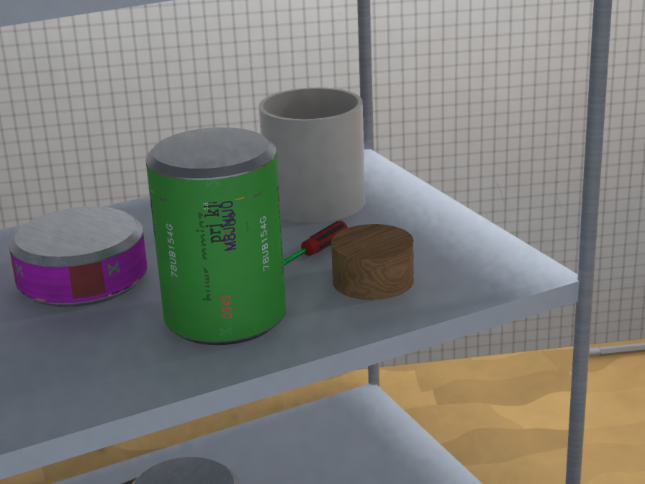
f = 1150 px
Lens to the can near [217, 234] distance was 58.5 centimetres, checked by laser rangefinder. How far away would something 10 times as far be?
585 centimetres

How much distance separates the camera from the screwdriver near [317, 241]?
about 71 centimetres

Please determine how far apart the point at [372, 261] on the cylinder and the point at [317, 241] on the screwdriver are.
about 7.2 centimetres

